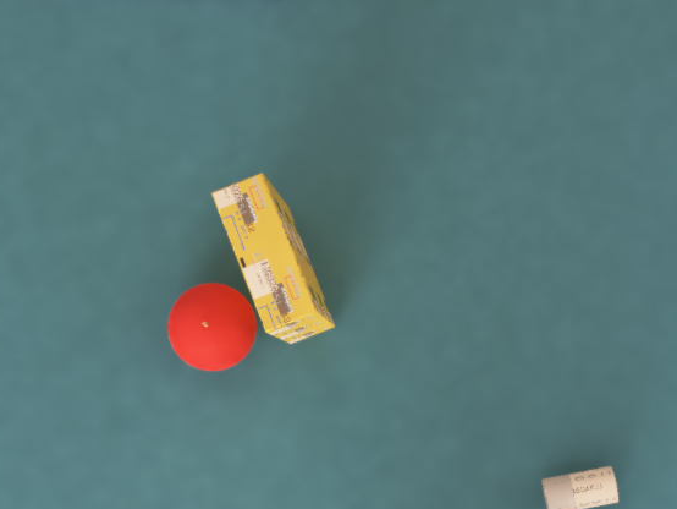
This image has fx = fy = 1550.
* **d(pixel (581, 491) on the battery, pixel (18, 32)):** 52 centimetres
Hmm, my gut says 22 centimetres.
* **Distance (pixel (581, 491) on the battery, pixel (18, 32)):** 52 centimetres
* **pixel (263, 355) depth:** 112 centimetres
